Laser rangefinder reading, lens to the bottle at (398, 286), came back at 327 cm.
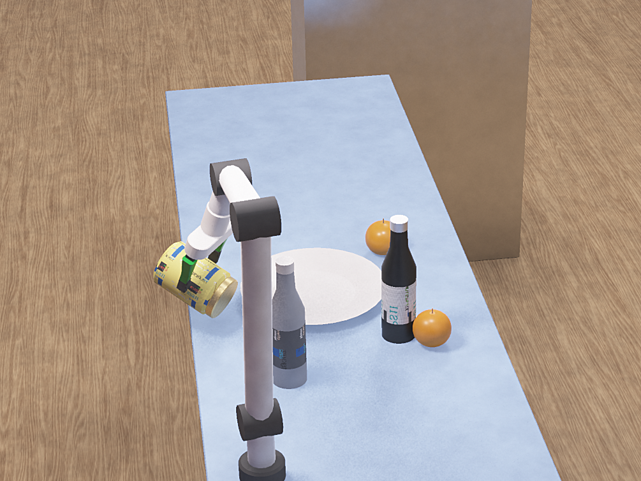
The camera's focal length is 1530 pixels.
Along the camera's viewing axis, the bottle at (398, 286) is 327 cm out.
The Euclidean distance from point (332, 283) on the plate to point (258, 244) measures 96 cm.
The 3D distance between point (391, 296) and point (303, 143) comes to 101 cm.
